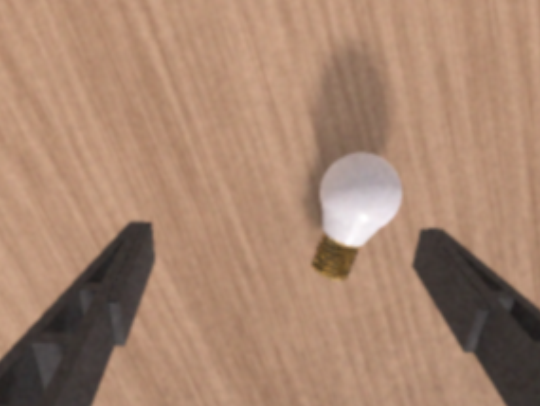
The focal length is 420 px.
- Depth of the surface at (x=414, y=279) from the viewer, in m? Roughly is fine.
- The surface at (x=414, y=279) sits about 0.16 meters away.
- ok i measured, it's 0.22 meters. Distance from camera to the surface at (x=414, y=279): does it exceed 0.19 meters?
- yes
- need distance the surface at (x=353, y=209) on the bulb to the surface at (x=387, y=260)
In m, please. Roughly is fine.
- 0.06 meters
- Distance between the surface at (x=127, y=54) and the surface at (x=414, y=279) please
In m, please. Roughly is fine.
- 0.18 meters
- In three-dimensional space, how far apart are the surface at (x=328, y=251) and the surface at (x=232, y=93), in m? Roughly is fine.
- 0.08 meters
